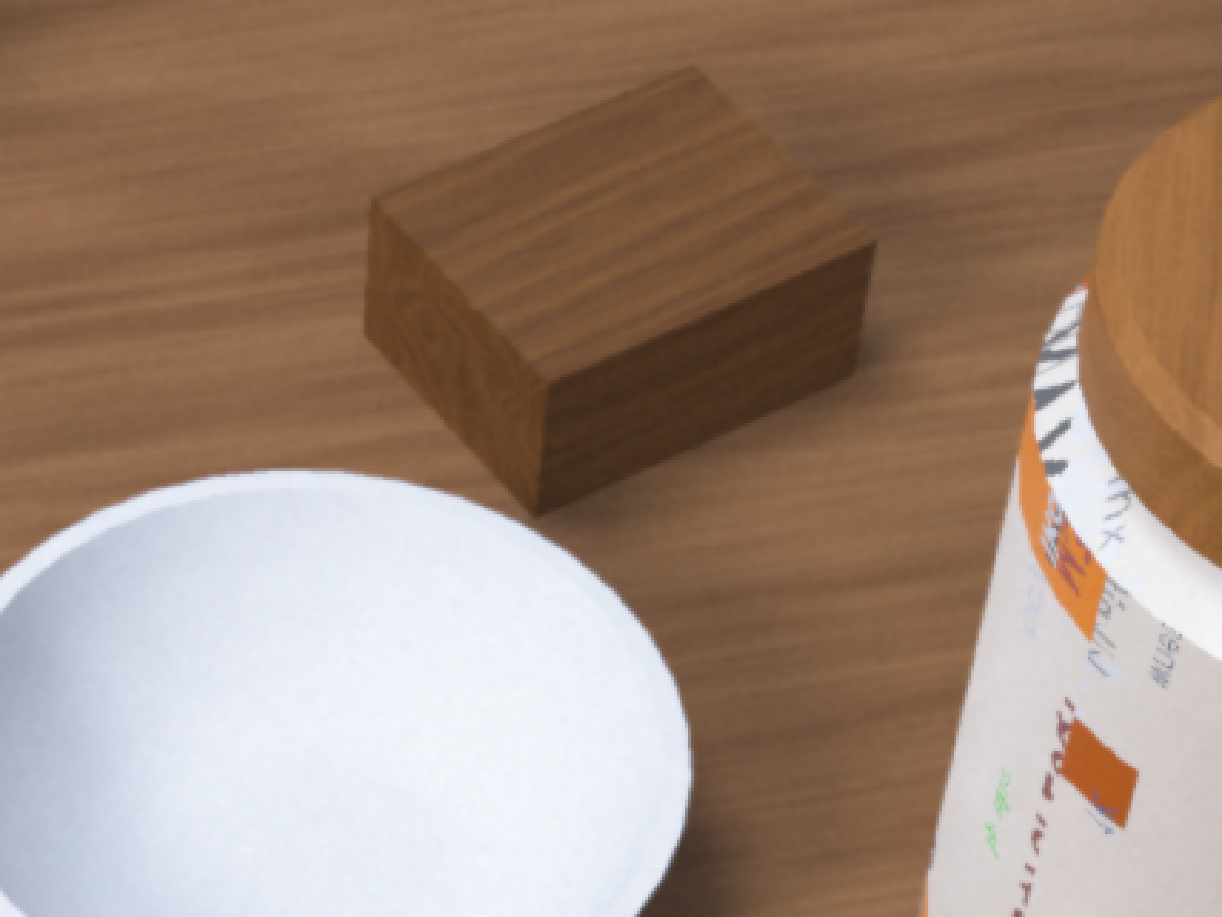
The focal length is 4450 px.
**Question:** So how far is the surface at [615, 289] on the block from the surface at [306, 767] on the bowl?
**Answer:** 8 centimetres.

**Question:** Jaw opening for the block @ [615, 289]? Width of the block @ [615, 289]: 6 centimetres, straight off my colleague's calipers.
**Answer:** 6 centimetres.

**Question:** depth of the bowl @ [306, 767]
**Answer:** 55 centimetres.

